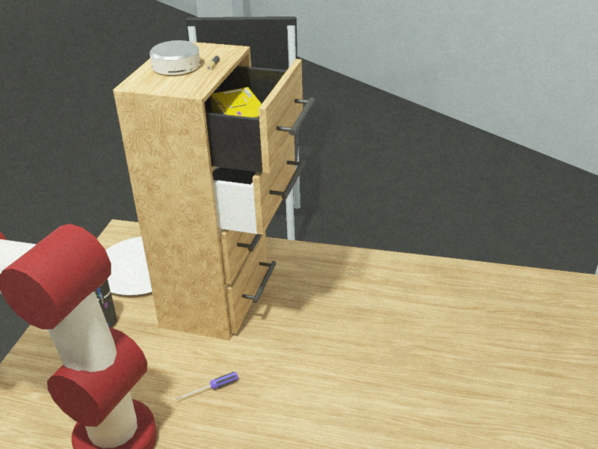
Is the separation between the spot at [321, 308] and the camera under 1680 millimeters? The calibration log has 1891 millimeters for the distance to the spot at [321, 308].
No
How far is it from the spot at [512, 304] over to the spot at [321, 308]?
Approximately 512 millimeters
